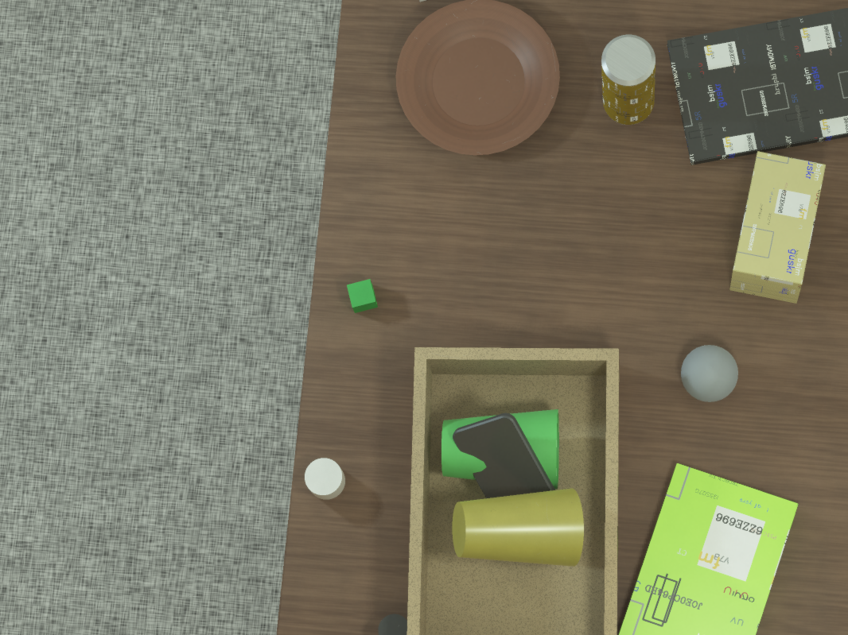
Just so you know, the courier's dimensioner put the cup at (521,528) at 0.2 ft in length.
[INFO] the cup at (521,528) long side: 0.2 ft
